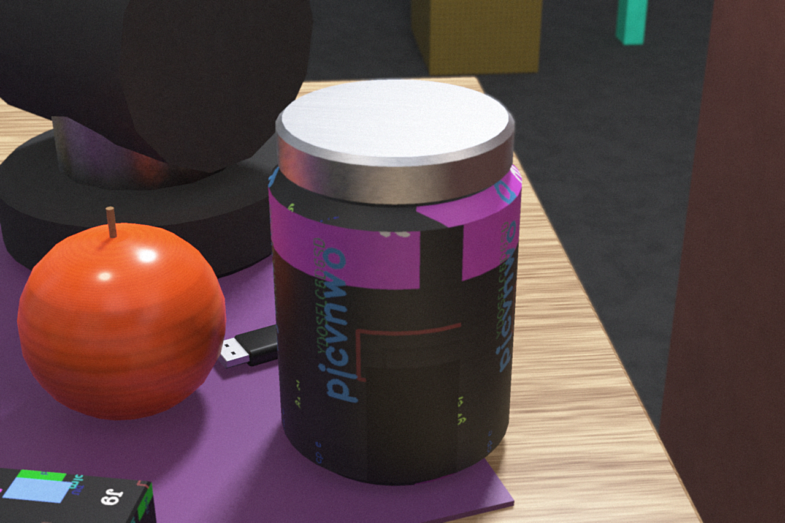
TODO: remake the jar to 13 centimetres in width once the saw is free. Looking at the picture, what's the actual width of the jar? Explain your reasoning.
Depth ≈ 34.1 cm
Edges: (273, 282), (516, 282)
Apparent size = 516 - 273 = 243 px
Focal length ≈ 1130 px
Physical size = depth * apparent size / focal length = 34.1 * 243 / 1130 = 7.3 cm
